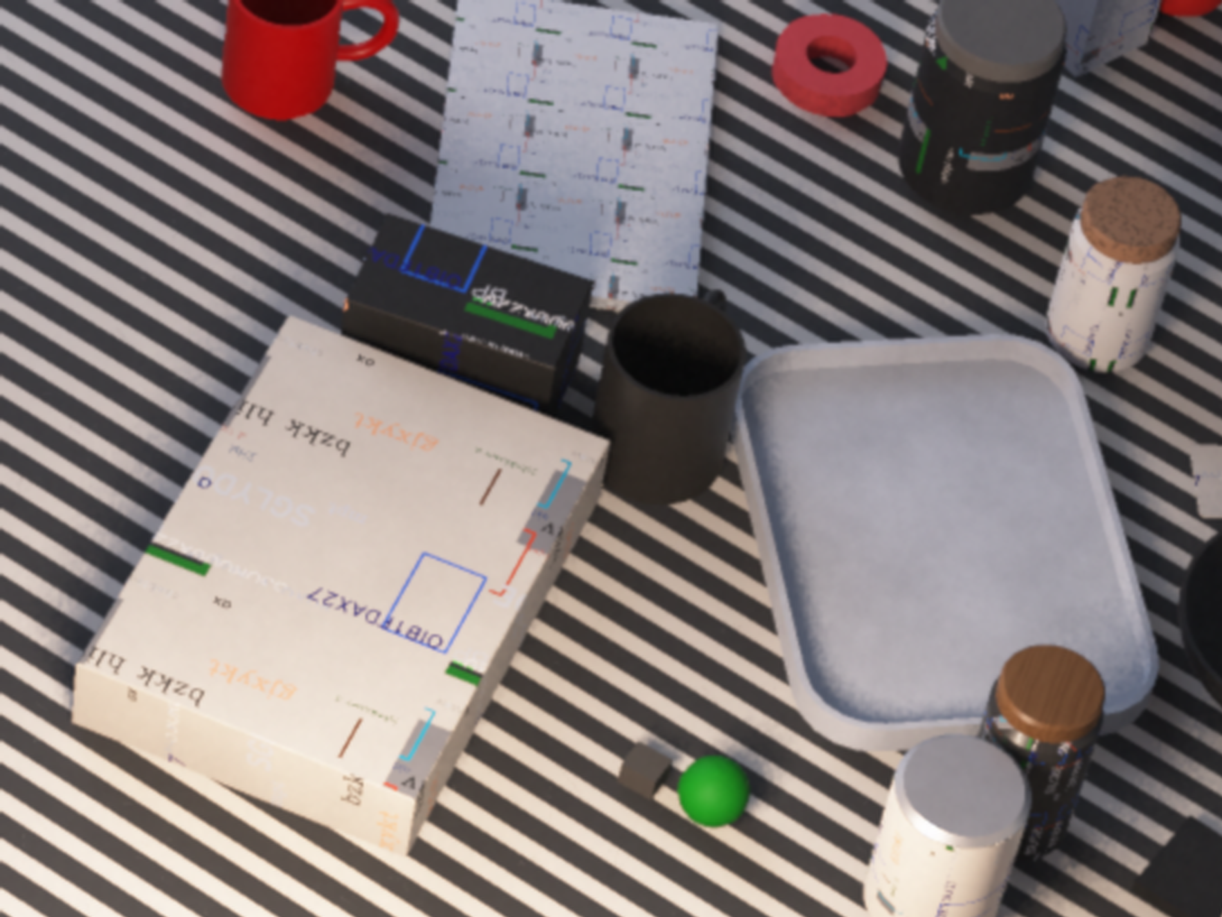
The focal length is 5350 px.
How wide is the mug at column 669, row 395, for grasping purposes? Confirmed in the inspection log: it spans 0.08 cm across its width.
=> 0.08 cm can't be right. It looks like about 0.08 m.
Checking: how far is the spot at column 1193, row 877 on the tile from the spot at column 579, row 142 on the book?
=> That's roughly 0.61 m.
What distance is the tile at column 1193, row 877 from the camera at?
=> The camera is 2.95 m from the tile at column 1193, row 877.
